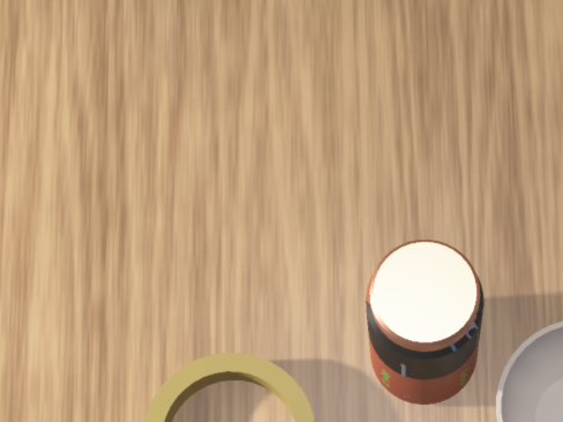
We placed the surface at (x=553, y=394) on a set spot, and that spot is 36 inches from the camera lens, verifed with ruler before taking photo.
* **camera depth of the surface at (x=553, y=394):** 36 inches
